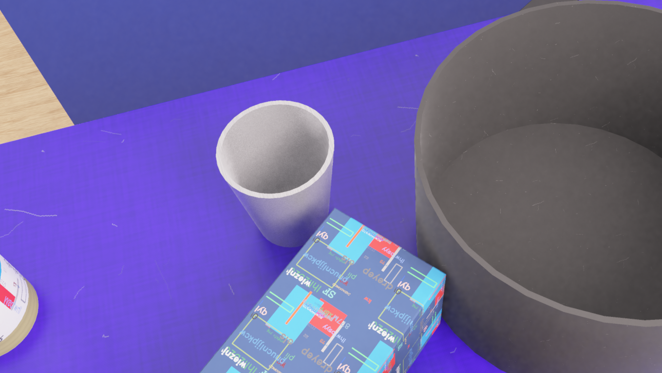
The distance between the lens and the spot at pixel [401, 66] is 55.1 cm.
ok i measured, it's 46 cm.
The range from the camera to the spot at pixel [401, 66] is 46 cm.
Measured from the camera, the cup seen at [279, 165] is 40 cm away.
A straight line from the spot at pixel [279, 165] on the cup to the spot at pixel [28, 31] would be 42.8 cm long.
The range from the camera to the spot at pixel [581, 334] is 27.7 cm.
